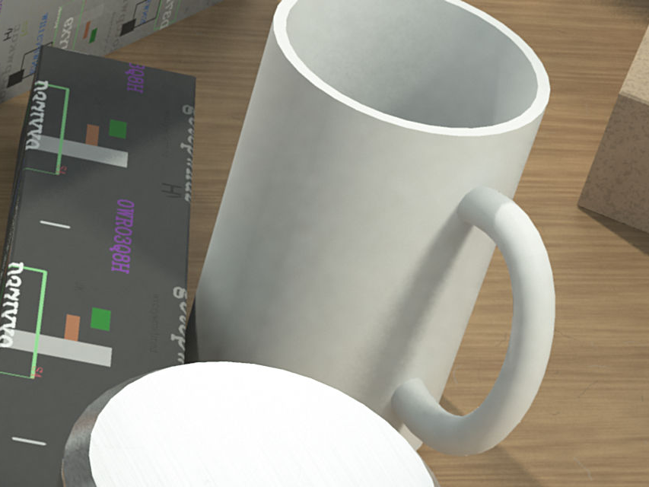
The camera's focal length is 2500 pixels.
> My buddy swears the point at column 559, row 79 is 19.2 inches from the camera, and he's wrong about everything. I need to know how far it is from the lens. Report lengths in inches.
about 32.9 inches
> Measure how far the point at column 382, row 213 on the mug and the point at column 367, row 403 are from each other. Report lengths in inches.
about 2.3 inches
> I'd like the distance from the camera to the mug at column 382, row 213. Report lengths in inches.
about 23.3 inches
